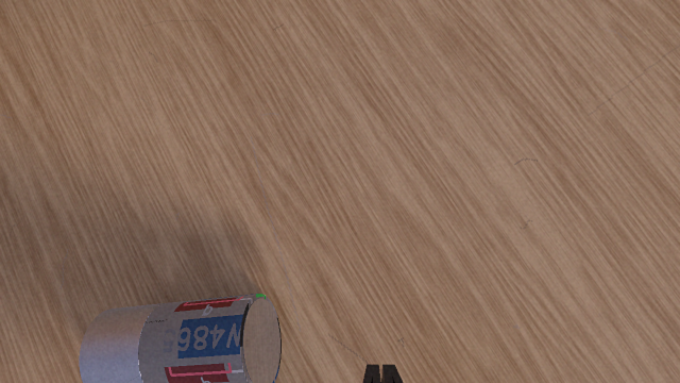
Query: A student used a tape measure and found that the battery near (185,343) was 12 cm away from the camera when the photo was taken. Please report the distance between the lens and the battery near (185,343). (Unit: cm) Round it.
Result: The camera is 12 cm from the battery near (185,343).
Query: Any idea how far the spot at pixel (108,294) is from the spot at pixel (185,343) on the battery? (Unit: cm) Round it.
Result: I get 5 cm.
